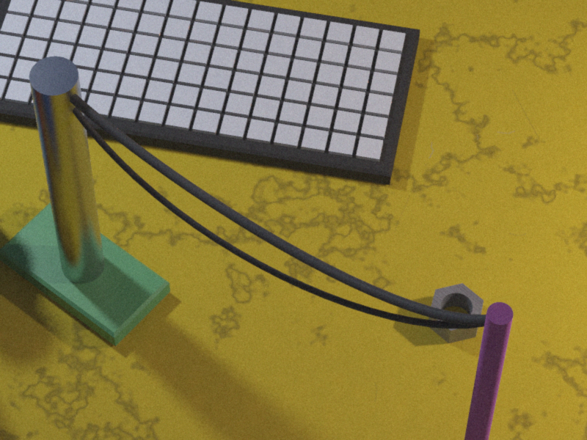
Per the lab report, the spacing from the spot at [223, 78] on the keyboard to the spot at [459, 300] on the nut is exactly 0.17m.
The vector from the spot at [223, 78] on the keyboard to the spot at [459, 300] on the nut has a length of 0.17m.
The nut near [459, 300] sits 0.93m from the camera.
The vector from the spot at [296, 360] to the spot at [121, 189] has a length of 0.13m.
